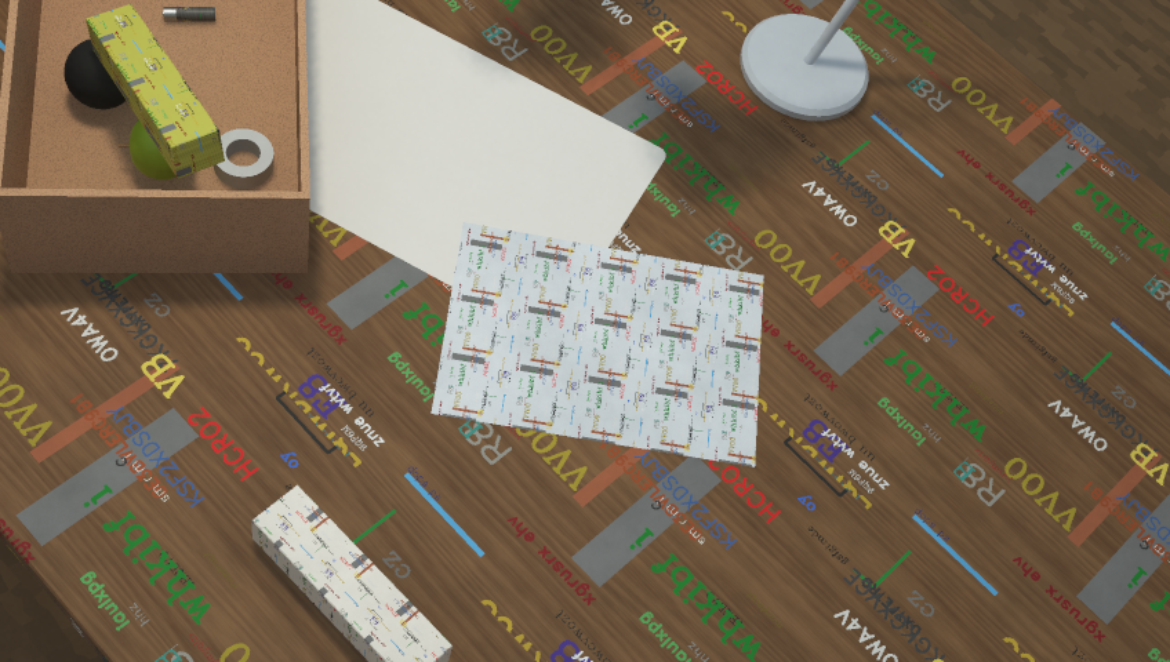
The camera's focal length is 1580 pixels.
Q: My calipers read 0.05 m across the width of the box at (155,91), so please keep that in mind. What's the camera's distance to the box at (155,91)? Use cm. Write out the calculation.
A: Physical size ~ 5.0 cm, as given
Edge pixels: (130, 106), (178, 74)
Size in the image = sqrt((178 - 130)**2 + (106 - 74)**2) = 58 px
Depth = focal length * physical size / size in the image = 1580 * 5.0 / 58 = 136.2 cm
